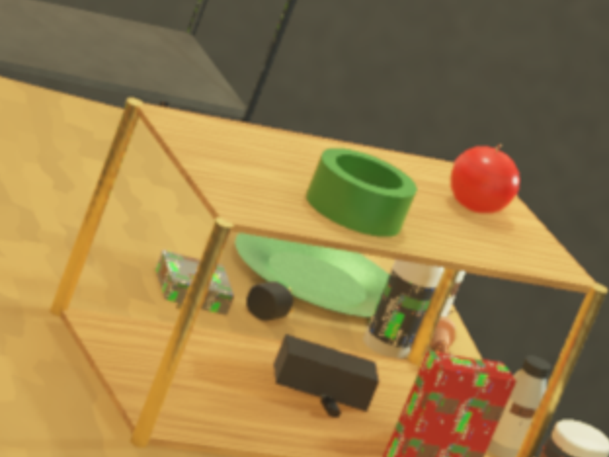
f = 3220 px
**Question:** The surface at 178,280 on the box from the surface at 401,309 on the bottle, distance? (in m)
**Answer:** 0.26

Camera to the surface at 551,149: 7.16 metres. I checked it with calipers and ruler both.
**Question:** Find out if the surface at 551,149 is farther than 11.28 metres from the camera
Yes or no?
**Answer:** no

